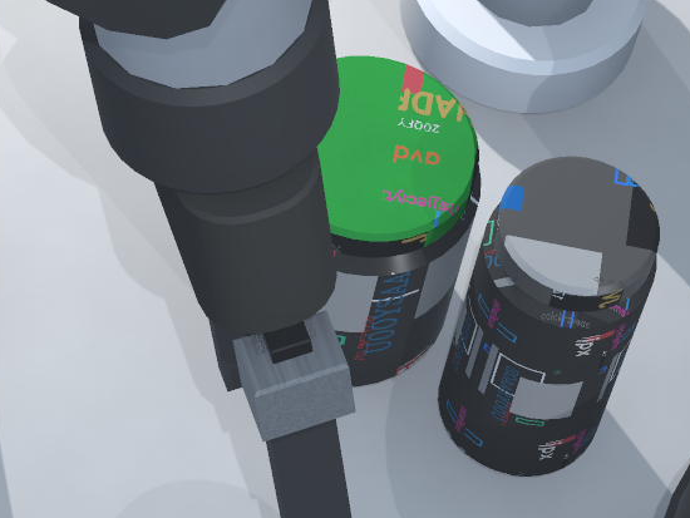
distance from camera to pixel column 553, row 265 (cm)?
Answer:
122.2 cm.
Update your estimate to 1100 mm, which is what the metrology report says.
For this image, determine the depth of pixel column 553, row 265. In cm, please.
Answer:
110 cm.
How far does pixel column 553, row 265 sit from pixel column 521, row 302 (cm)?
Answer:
1.9 cm.
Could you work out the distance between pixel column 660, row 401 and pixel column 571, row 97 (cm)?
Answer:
12.1 cm.
